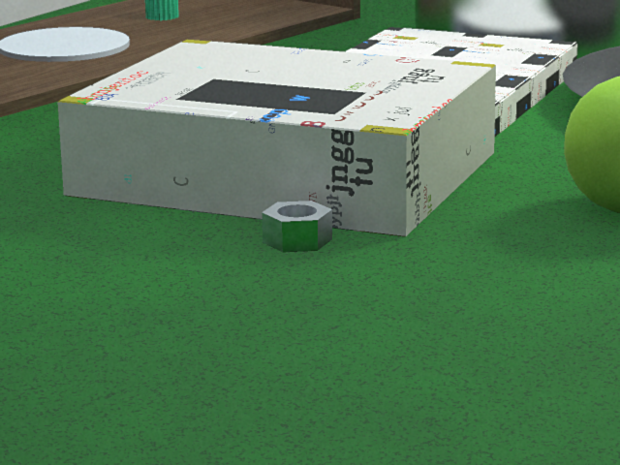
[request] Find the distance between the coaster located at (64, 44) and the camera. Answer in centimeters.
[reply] The range from the camera to the coaster located at (64, 44) is 128.7 cm.
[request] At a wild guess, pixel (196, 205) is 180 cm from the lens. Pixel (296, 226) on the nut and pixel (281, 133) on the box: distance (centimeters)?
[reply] In the real scene, pixel (296, 226) on the nut and pixel (281, 133) on the box are separated by 6 cm, point to point.
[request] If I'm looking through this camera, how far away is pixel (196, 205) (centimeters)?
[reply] The camera is separated from pixel (196, 205) by 94.4 cm.
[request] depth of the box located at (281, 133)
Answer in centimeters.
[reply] The camera depth at the box located at (281, 133) is 90.9 cm.
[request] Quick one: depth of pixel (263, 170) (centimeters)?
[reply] Along the camera's viewing axis, pixel (263, 170) is 92.1 cm out.
